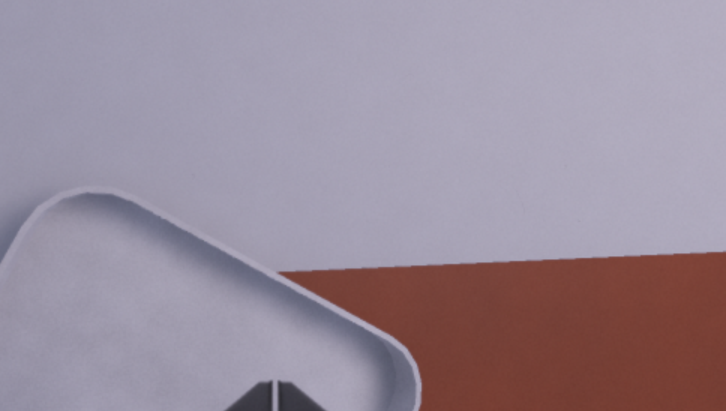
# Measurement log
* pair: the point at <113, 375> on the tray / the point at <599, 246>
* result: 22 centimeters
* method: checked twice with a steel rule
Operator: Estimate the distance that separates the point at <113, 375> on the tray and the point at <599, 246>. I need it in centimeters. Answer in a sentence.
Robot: I get 22 centimeters.
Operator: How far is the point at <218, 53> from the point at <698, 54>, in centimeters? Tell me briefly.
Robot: Straight line: 22.9 centimeters.
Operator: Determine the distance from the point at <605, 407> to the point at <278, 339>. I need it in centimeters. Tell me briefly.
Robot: 16.7 centimeters
